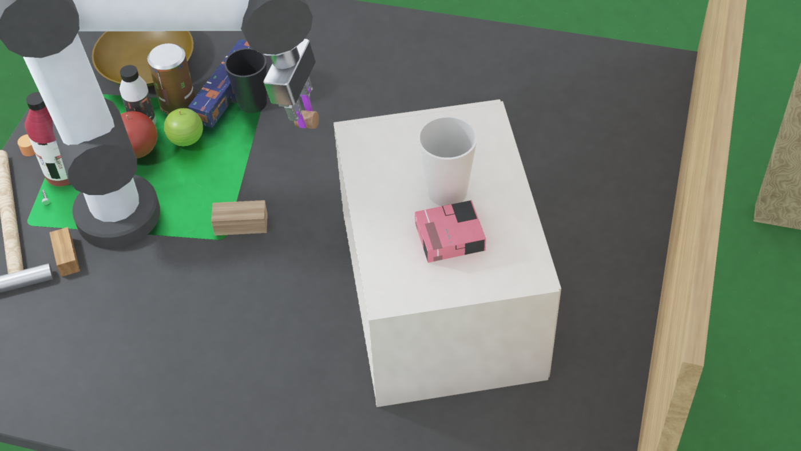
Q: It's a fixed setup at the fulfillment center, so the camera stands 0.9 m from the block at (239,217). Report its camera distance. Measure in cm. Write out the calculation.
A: Distance ~ 90.0 cm, as given
There's nothing to calculate: the depth is 90.0 cm.
